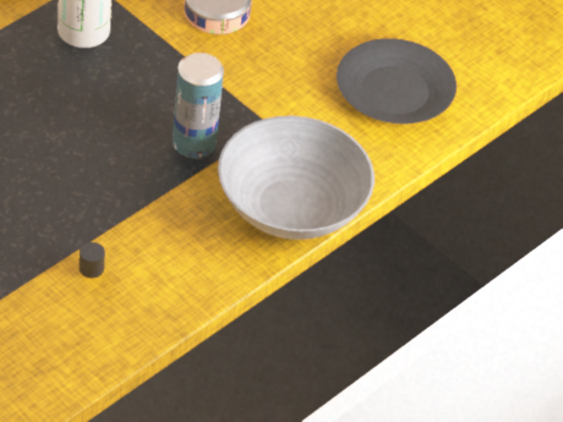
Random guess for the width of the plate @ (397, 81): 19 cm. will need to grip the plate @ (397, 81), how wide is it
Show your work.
Distance from the camera ~ 281.2 cm
Edge pixels: (337, 80), (455, 80)
Apparent size = 455 - 337 = 118 px
Focal length ~ 2270 px
Physical size = distance from the camera * apparent size / focal length = 281.2 * 118 / 2270 = 14.6 cm
